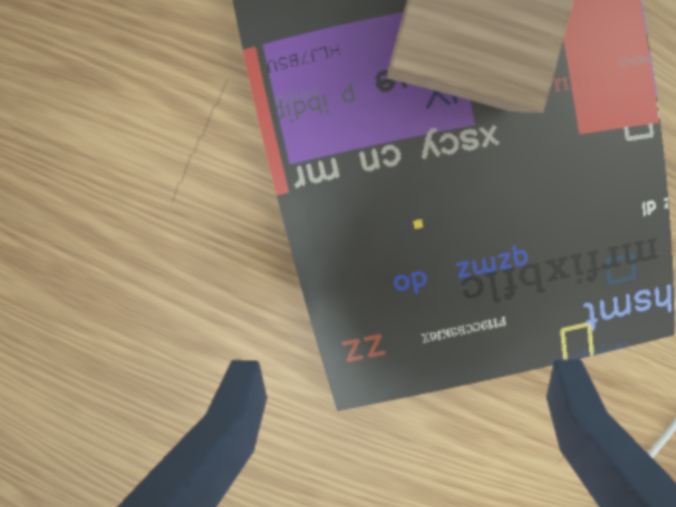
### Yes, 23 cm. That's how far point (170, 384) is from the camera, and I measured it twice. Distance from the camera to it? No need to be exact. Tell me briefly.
It's 23 cm.

